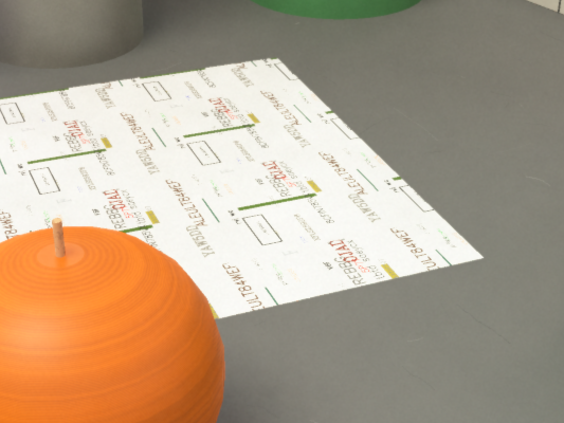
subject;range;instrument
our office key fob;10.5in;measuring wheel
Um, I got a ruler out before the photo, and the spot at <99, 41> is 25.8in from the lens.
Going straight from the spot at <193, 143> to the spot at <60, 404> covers 11.3in.
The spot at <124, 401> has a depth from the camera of 12in.
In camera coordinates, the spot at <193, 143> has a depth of 22.6in.
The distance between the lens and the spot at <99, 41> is 25.8in.
